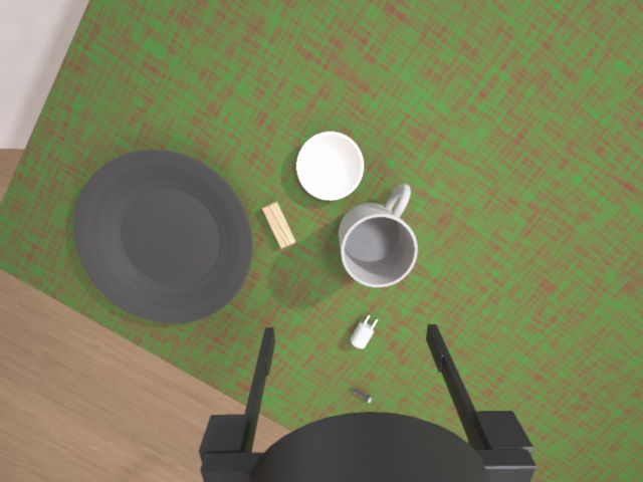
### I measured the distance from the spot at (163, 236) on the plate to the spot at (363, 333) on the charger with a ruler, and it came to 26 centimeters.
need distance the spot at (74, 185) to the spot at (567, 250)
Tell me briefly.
Straight line: 56.9 centimeters.

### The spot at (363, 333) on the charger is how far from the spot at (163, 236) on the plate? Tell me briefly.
You said it's 26 centimeters.

